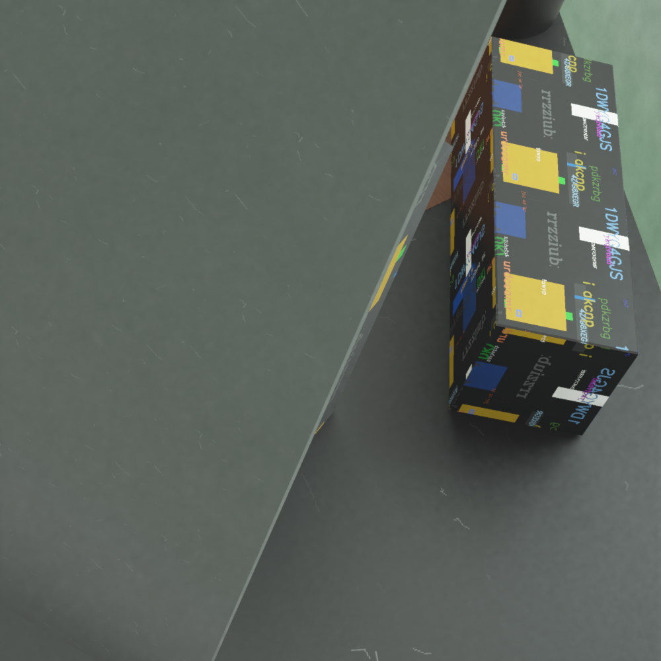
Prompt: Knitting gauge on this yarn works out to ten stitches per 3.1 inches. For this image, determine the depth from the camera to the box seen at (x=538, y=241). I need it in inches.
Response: approx. 29.8 inches

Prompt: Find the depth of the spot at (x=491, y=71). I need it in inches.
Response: approx. 32.6 inches

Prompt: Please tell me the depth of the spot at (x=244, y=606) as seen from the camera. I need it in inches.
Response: approx. 26.8 inches

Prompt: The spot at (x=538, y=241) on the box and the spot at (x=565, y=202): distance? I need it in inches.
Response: approx. 1.4 inches

